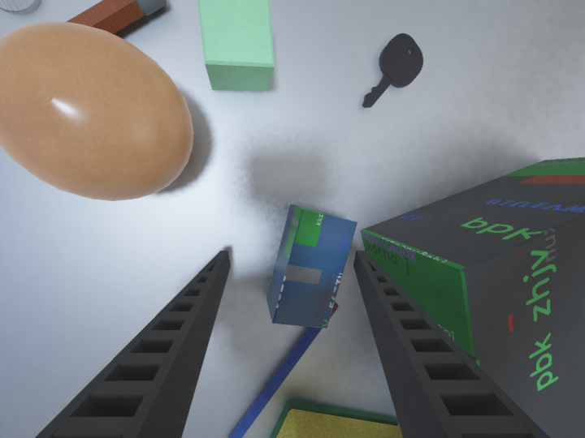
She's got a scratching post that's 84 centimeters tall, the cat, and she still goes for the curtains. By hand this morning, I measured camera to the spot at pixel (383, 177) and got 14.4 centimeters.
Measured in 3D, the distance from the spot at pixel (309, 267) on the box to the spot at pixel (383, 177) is 7.8 centimeters.
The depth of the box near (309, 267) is 11.2 centimeters.
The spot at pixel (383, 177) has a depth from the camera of 14.4 centimeters.
